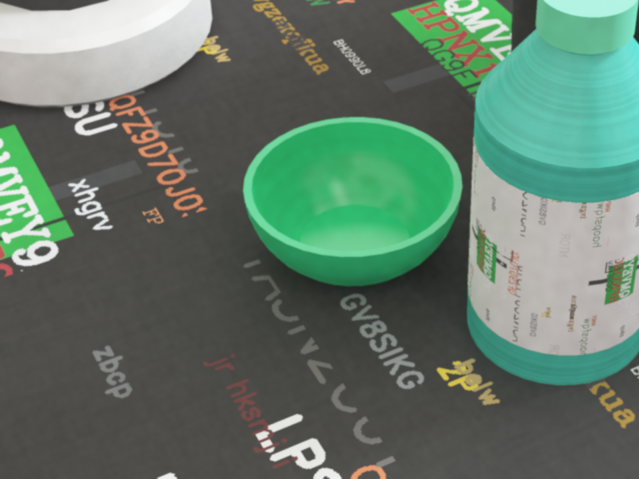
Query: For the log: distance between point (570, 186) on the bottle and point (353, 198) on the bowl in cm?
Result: 14.4cm
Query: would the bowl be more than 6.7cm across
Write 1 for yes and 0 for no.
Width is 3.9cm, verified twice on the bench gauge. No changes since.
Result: 0
